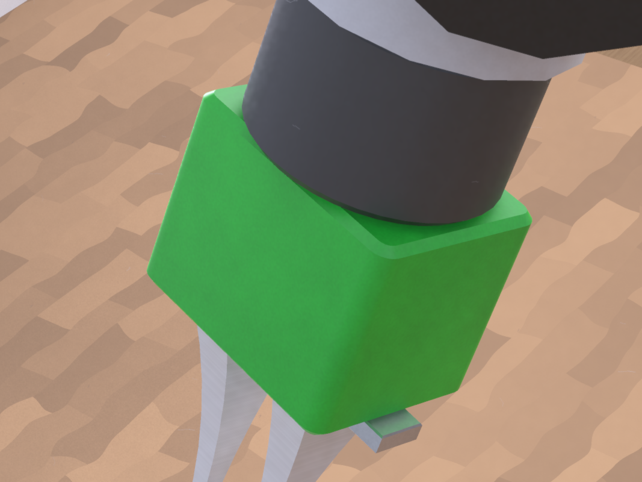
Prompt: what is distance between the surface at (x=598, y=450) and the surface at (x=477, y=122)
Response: 578 mm.

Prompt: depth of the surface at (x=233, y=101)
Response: 551 mm.

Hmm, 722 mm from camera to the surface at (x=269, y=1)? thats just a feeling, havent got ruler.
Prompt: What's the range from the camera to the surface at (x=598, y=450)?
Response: 1064 mm.

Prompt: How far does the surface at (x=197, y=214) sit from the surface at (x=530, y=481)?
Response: 523 mm.

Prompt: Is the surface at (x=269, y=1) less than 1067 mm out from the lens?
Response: No.

